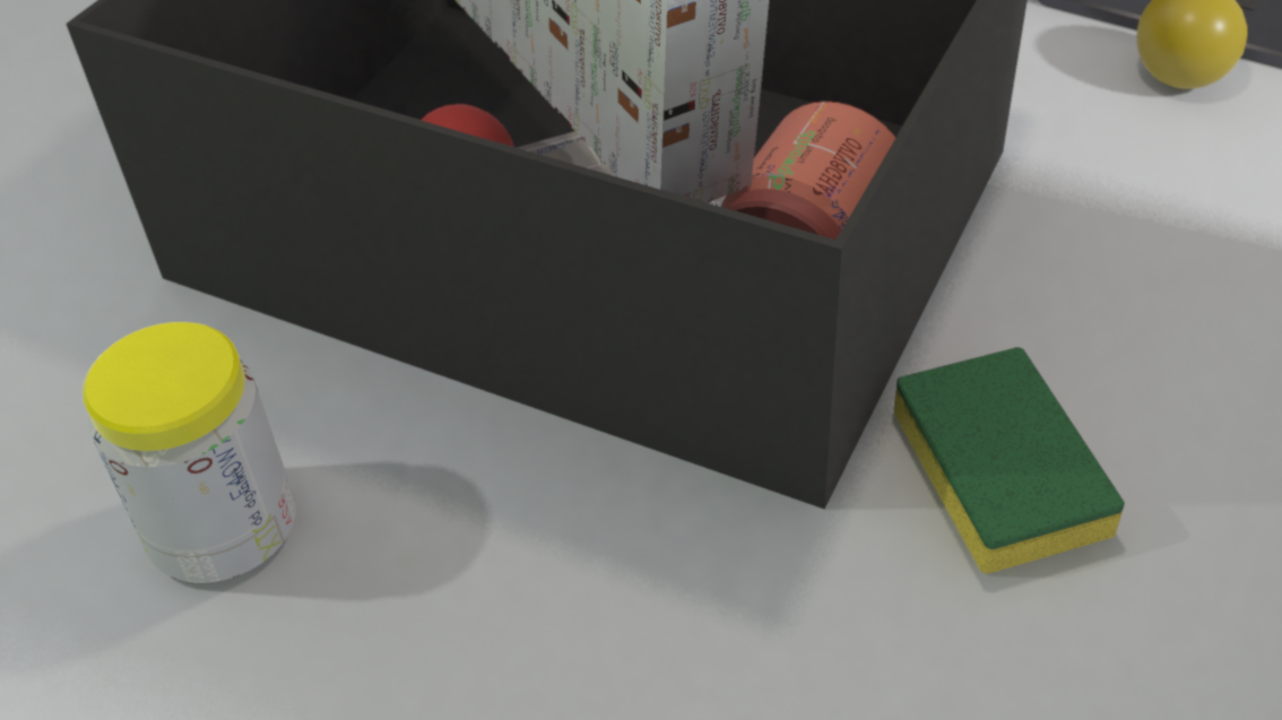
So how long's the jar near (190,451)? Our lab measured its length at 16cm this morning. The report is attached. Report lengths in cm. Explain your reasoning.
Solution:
Actual span = 16.0 cm, as given
Answer: 16.0 cm
